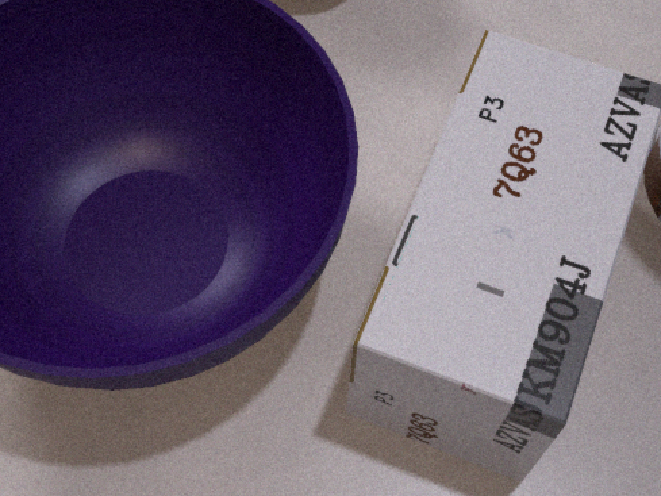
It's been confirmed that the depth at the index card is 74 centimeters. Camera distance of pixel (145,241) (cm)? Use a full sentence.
Relative to the camera, pixel (145,241) sits at a depth of 38.1 cm.
